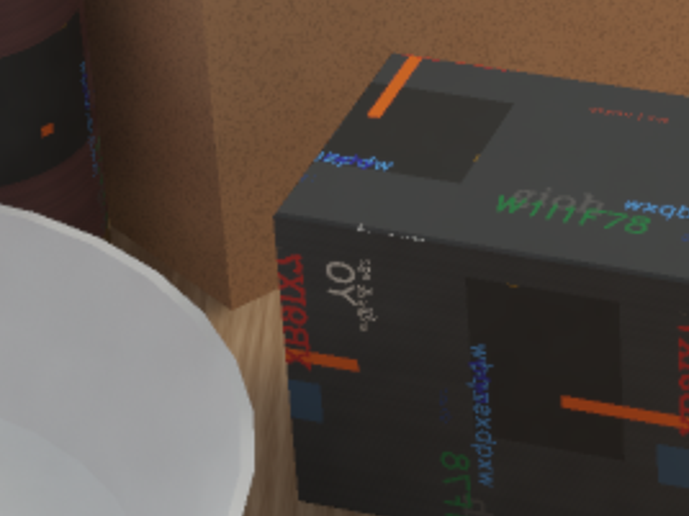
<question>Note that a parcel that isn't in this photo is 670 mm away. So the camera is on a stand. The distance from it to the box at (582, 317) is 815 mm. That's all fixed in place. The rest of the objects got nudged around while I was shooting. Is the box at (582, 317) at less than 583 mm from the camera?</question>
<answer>No</answer>
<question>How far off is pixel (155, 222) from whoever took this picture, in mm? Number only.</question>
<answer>948</answer>
